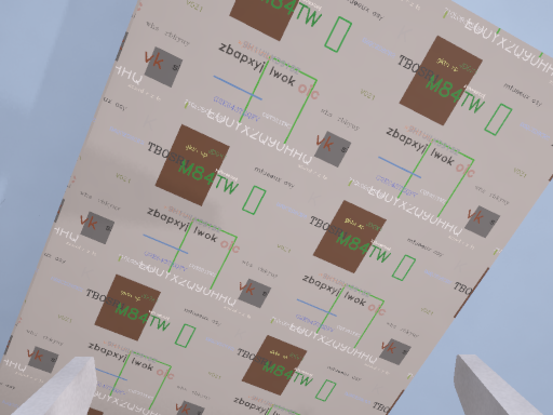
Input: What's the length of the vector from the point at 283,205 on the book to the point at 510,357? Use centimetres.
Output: Roughly 13 cm
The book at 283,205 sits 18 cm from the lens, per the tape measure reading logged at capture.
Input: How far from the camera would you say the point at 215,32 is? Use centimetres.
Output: Roughly 16 cm
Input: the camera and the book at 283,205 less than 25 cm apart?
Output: Yes
